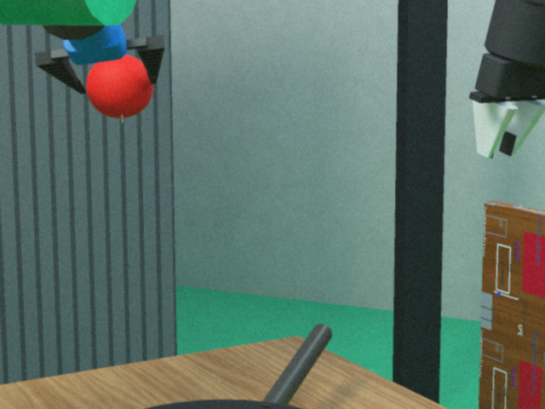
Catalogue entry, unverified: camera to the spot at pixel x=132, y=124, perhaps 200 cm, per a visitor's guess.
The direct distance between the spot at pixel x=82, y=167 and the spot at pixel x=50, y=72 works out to 94 cm.
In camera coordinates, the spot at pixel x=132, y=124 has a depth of 225 cm.
